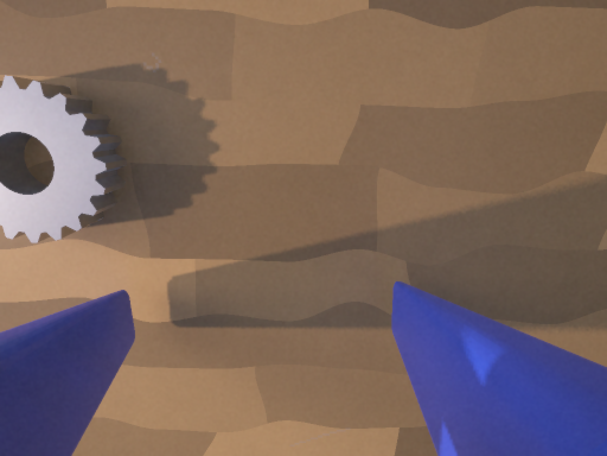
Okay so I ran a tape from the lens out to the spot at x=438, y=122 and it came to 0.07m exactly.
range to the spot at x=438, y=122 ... 0.07m
